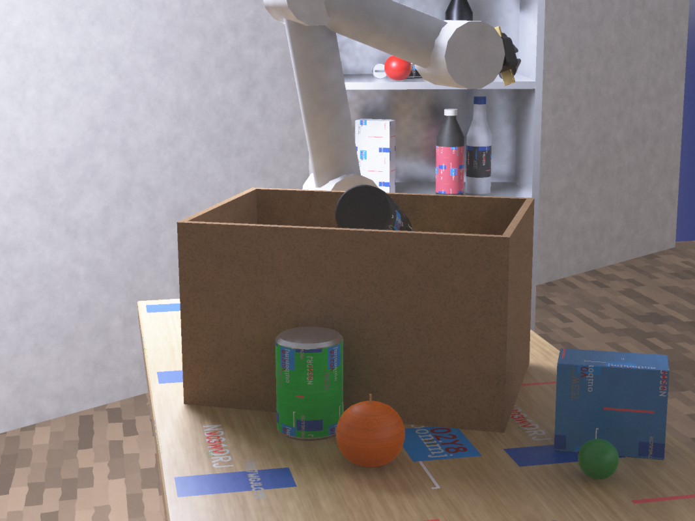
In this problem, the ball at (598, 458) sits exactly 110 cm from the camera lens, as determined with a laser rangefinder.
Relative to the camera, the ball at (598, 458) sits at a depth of 110 cm.
